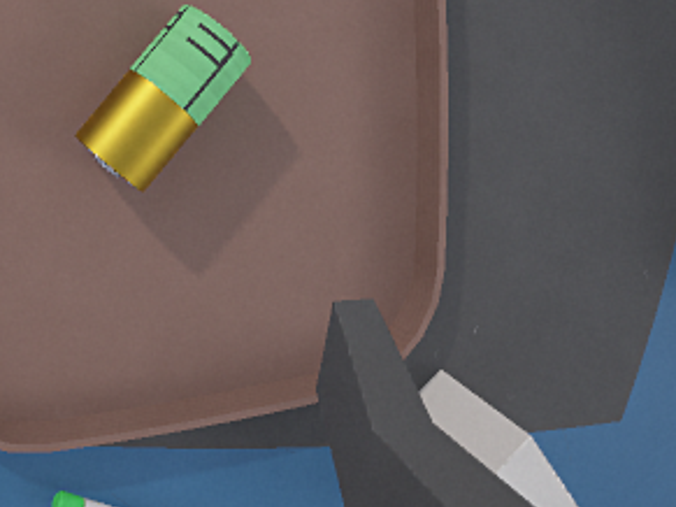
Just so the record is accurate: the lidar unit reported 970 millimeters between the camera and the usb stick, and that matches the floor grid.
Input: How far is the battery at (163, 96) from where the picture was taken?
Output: ~197 millimeters
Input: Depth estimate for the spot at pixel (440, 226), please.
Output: ~264 millimeters
